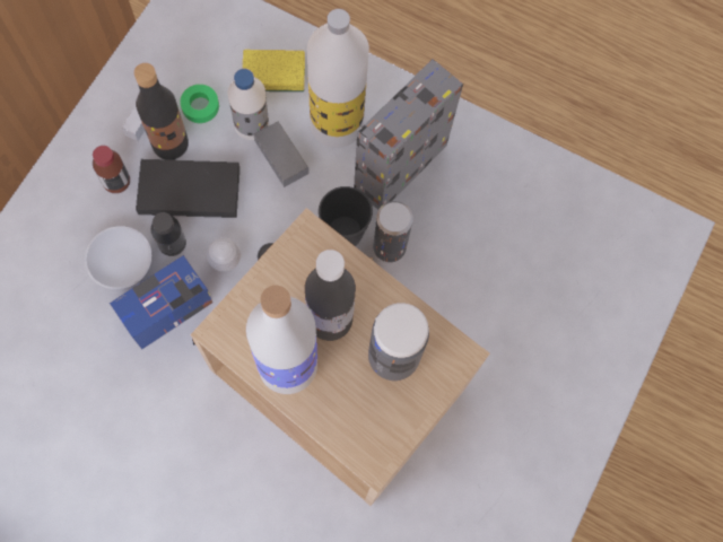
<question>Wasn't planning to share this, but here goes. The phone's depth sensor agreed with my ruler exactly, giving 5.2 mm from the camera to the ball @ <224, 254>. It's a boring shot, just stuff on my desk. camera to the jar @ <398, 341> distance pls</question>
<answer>~1112 mm</answer>
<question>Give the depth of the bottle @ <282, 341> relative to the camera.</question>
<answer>~1029 mm</answer>
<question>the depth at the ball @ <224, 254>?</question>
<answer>I think there's been a mix-up: it looks like 1470 mm, not 5.2 mm.</answer>
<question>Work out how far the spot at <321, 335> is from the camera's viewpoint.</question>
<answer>~1239 mm</answer>
